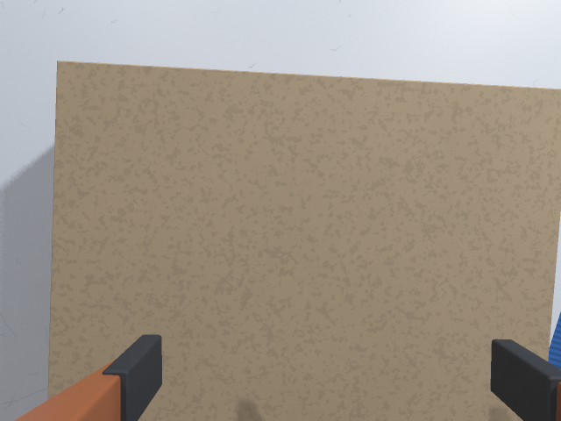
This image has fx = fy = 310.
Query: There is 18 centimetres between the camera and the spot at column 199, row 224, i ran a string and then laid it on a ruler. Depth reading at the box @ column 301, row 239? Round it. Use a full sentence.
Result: The scene depth at the box @ column 301, row 239 is 18 centimetres.
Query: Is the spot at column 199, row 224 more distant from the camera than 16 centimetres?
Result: yes
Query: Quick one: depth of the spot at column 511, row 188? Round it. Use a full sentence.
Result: Seen from the camera, the spot at column 511, row 188 lies at a depth of 18 centimetres.
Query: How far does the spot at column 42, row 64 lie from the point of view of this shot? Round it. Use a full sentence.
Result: The distance between the lens and the spot at column 42, row 64 is 24 centimetres.
